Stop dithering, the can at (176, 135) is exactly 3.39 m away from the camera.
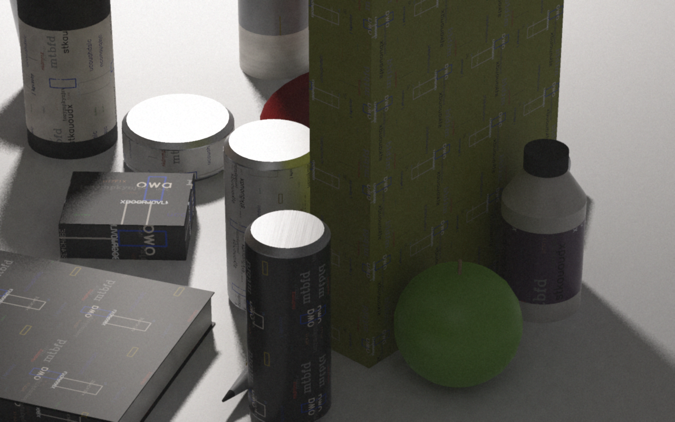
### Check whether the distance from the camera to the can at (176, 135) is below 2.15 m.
No.

